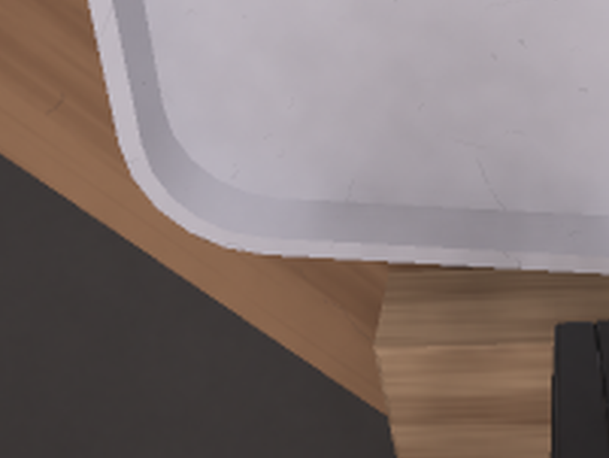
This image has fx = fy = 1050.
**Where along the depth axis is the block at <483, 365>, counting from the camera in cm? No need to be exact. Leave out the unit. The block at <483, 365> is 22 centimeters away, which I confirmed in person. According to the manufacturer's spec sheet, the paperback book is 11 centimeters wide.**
22

